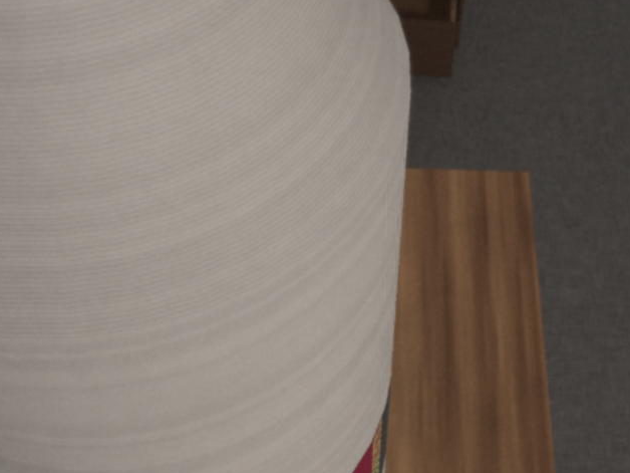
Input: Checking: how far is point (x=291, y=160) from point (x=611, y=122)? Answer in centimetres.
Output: 169.2 centimeters
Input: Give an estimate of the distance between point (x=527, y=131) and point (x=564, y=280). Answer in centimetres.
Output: 29.6 centimeters
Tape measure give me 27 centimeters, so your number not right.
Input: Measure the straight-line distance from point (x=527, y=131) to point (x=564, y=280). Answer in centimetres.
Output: 27 centimeters
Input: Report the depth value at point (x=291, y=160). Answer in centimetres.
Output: 11.5 centimeters
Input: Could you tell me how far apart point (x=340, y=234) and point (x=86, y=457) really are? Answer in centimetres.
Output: 4.4 centimeters
